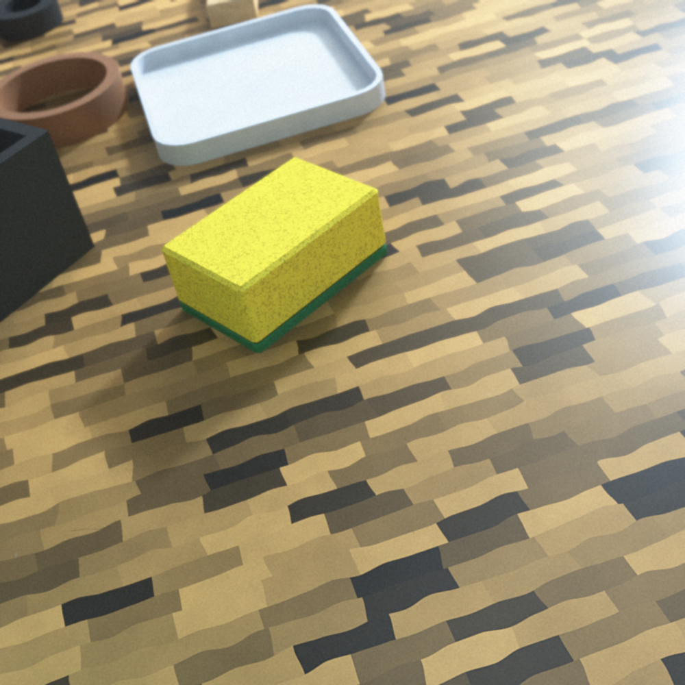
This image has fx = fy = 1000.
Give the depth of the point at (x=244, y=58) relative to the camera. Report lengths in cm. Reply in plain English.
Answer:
Relative to the camera, the point at (x=244, y=58) sits at a depth of 70.5 centimetres.
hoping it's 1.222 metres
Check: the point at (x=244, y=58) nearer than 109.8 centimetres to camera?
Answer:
yes
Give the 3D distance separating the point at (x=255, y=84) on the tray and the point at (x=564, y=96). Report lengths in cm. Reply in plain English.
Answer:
A string stretched from the point at (x=255, y=84) on the tray to the point at (x=564, y=96) would measure 20.8 centimetres.
